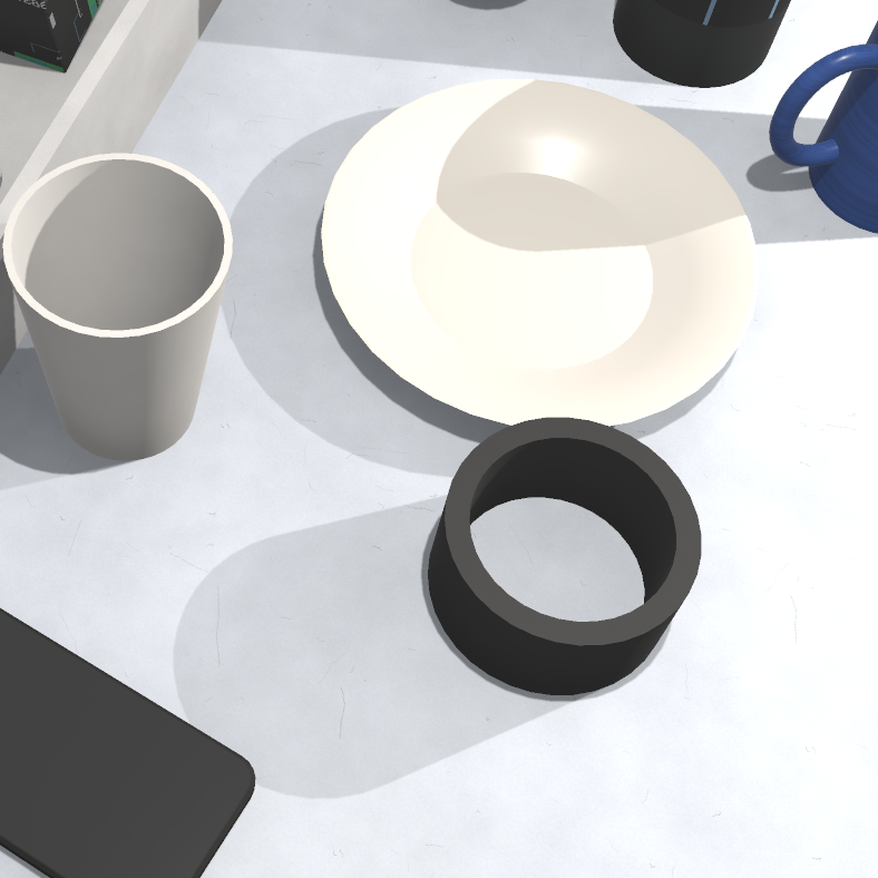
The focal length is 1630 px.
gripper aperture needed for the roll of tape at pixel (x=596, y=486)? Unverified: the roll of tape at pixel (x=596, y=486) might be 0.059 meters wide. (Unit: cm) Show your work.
Distance from the camera: about 59.5 cm
Edge pixels: (447, 498), (676, 613)
Apparent size = sqrt((676 - 447)^2 + (613 - 498)^2) = 256 px
True size = distance from the camera * apparent size / focal length = 59.5 * 256 / 1630 = 9.3 cm
